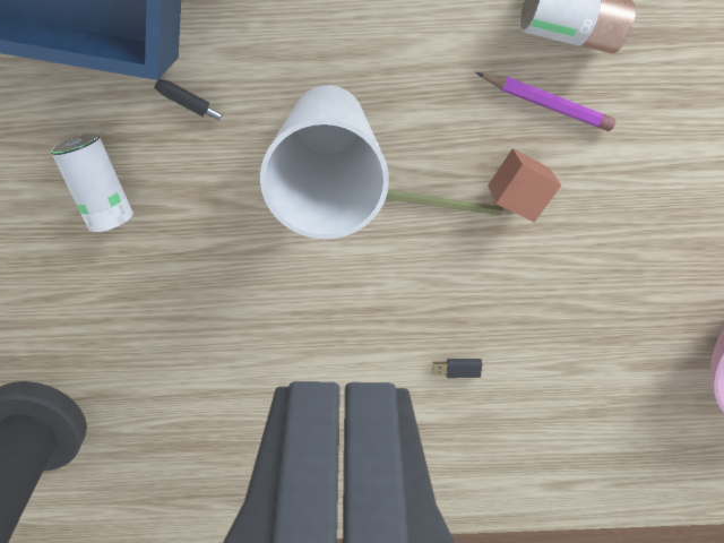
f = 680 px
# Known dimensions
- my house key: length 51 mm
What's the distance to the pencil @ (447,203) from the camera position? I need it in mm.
503
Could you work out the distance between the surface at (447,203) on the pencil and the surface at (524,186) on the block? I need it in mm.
59
